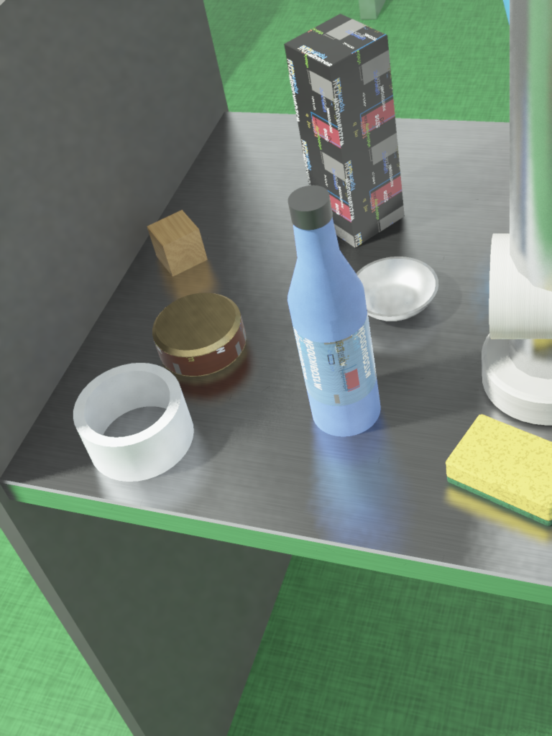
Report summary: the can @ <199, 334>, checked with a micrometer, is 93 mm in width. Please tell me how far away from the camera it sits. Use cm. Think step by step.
Actual size ≈ 9.3 cm (given)
Edges: (156, 348), (241, 320)
Apparent size = √((241 − 156)² + (348 − 320)²) = 89 px
Focal length ≈ 1000 px
Depth = focal length × actual size ÷ apparent size = 1000 × 9.3 ÷ 89 = 104.5 cm
